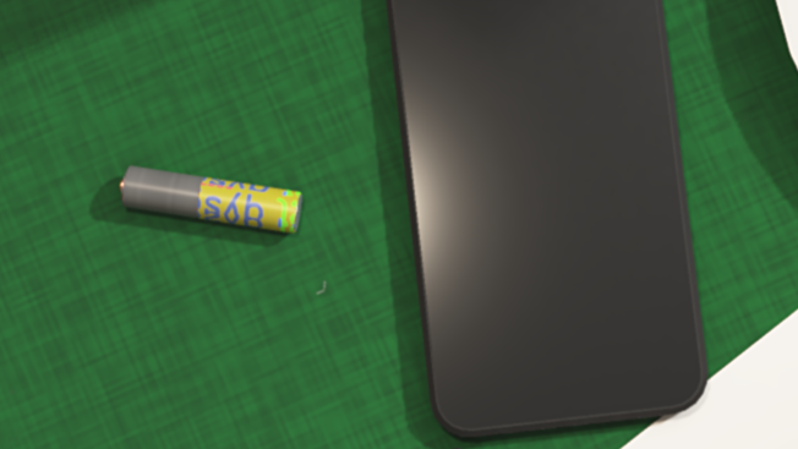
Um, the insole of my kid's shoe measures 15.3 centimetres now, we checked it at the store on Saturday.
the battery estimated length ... 4.5 centimetres
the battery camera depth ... 54.1 centimetres
